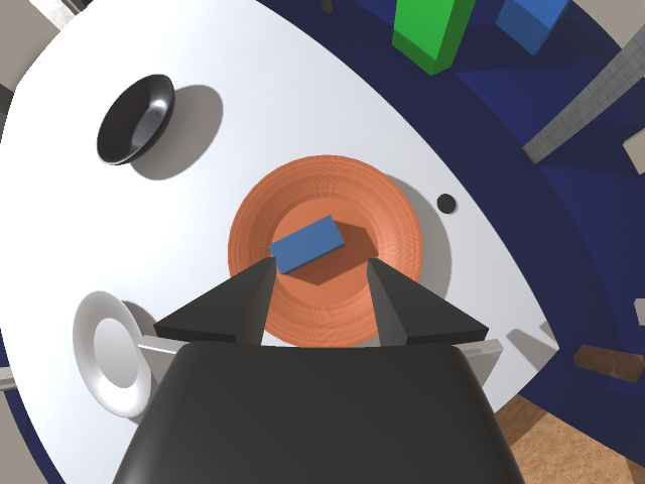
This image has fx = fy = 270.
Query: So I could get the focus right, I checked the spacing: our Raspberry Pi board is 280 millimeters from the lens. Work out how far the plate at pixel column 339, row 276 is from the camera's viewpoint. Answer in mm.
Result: Approx. 261 millimeters
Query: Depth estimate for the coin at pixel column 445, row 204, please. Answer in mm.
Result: Approx. 263 millimeters
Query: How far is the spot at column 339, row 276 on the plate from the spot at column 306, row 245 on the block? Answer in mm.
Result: Approx. 45 millimeters
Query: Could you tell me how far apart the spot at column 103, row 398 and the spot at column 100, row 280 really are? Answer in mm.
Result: Approx. 176 millimeters
